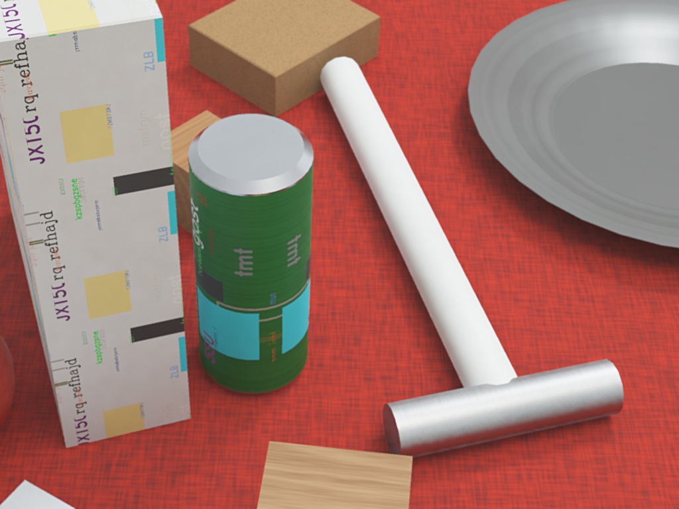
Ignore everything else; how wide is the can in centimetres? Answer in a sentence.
It's about 5.2 cm across.
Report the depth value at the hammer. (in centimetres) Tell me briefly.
Maybe 61.8 cm.
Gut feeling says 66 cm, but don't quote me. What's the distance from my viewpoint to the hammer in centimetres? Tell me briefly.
Roughly 61.8 cm.
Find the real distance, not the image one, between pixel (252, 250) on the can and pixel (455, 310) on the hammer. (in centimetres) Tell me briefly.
Around 12.8 cm.
